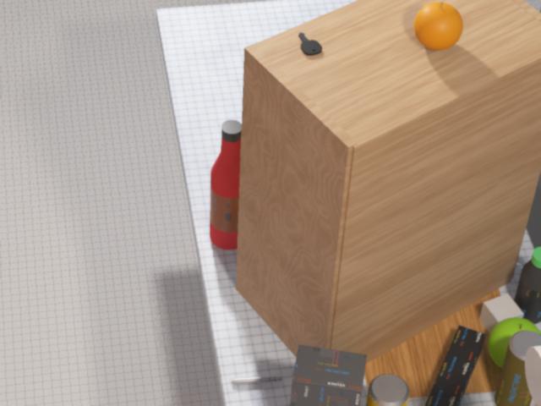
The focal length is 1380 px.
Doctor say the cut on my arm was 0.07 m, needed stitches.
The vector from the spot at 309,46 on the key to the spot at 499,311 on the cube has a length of 0.53 m.
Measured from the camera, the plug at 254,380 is 1.93 m away.
